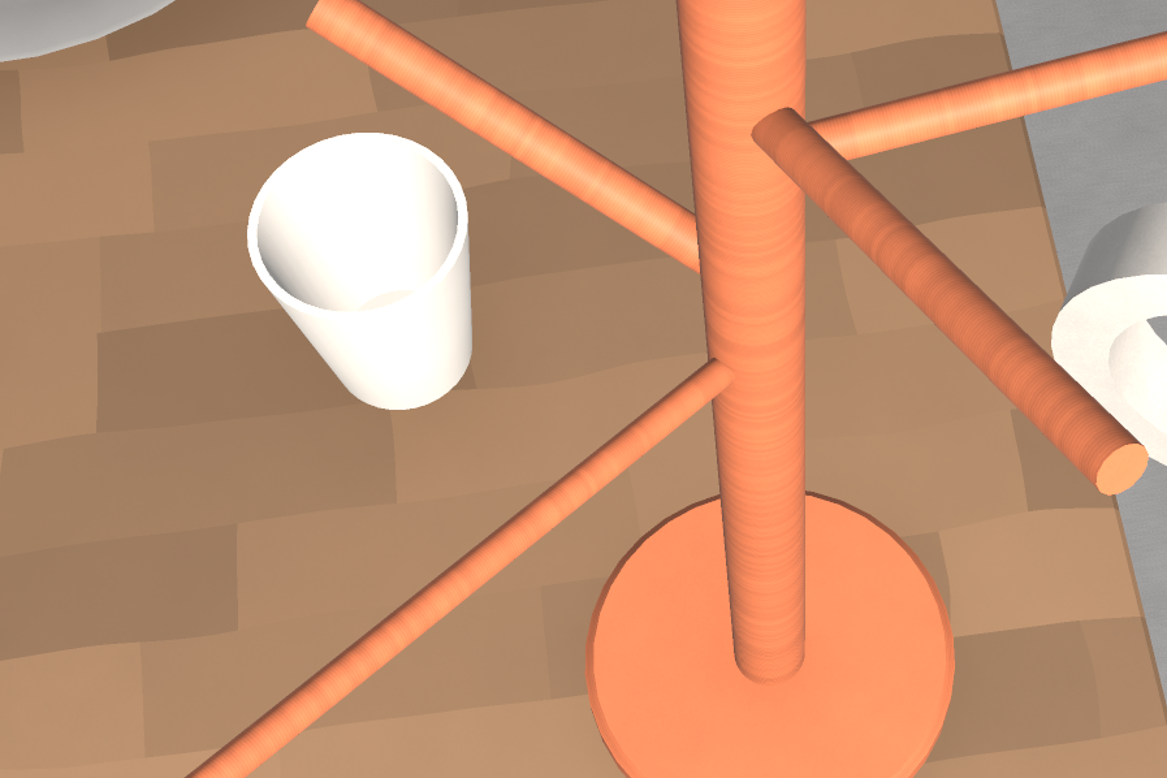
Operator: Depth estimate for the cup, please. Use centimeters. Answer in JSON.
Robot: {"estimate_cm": 70.1}
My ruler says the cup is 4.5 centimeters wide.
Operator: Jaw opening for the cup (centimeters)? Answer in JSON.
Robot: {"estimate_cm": 4.5}
